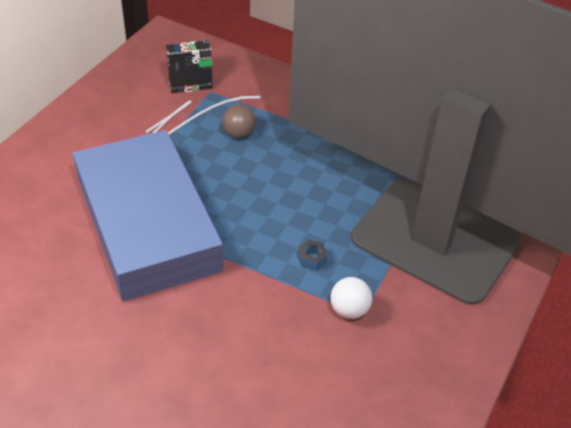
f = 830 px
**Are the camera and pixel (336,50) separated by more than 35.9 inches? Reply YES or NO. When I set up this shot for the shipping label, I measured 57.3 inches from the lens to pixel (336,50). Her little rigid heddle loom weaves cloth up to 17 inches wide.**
YES

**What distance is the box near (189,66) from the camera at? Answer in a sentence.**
The camera is 72.5 inches from the box near (189,66).

